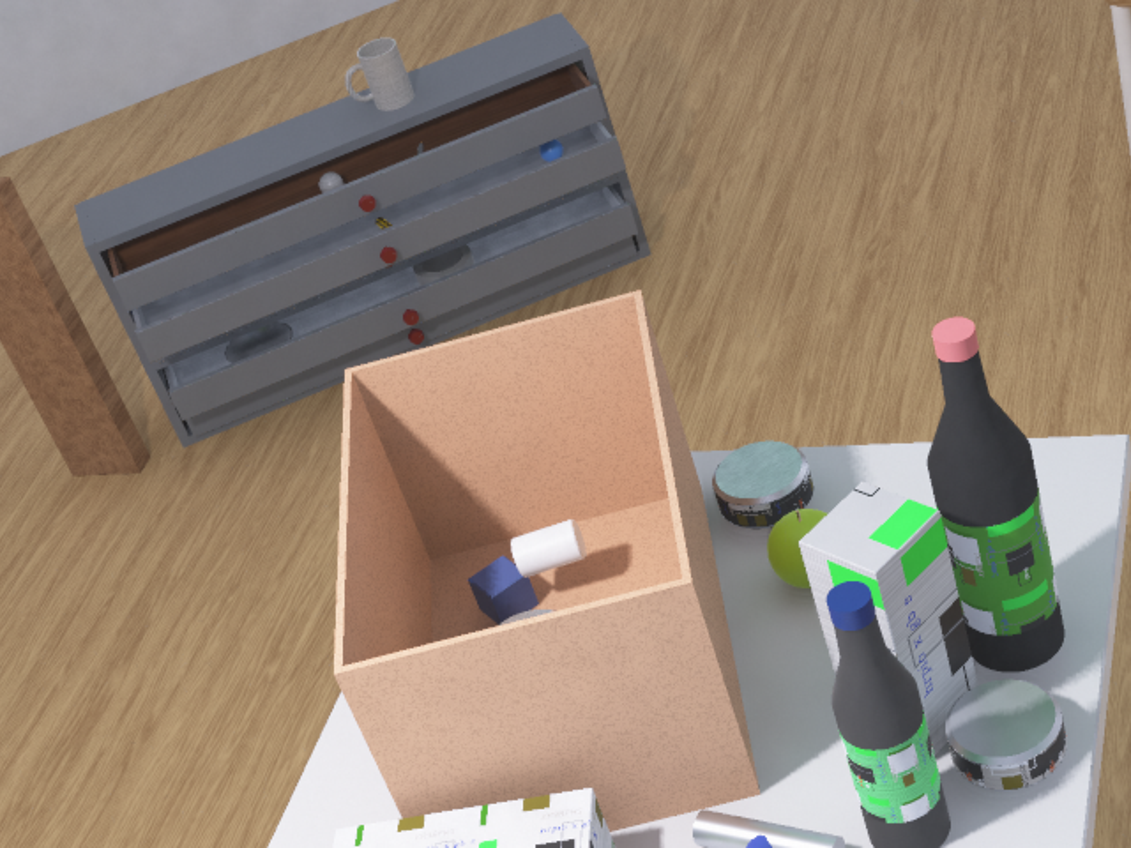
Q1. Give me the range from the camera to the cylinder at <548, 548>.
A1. about 1.76 m

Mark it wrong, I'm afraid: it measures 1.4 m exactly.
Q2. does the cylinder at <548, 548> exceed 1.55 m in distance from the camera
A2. no

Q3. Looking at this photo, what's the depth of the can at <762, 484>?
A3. about 1.44 m

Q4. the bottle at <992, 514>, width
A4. about 0.06 m

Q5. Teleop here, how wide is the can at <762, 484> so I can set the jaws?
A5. about 0.07 m

